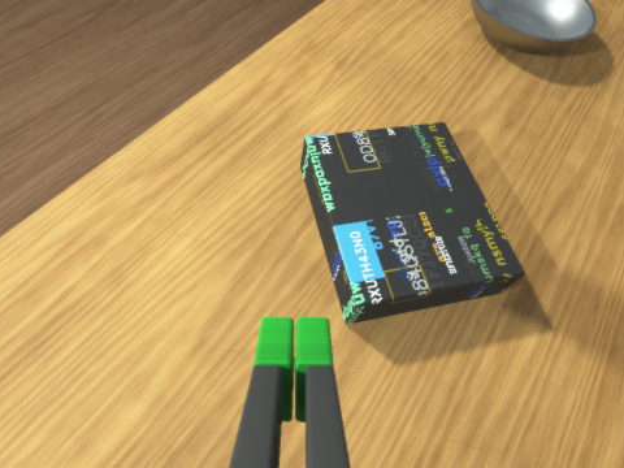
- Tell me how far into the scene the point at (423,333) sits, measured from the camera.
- about 20.3cm
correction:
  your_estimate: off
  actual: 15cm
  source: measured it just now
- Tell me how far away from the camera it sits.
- 15cm
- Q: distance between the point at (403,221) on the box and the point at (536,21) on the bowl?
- about 19.5cm
